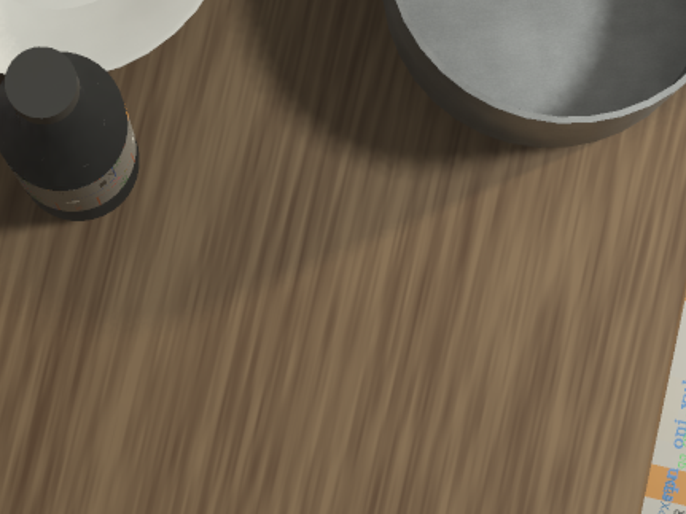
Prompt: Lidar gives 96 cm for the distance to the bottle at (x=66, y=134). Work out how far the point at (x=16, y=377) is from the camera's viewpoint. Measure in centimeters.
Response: 109.9 centimetres

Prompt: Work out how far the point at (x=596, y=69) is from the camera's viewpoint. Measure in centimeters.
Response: 111.5 centimetres

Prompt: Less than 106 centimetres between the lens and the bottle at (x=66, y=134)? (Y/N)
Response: Y

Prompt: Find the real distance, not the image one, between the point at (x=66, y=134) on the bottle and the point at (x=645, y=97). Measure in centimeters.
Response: 26.9 centimetres

